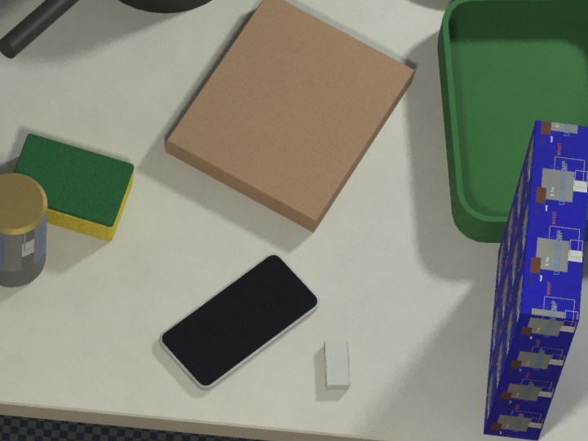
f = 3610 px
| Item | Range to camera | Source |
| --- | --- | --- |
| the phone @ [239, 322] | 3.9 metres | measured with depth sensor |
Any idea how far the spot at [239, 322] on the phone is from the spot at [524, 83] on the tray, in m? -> 0.45 metres
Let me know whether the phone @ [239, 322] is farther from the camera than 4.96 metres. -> no
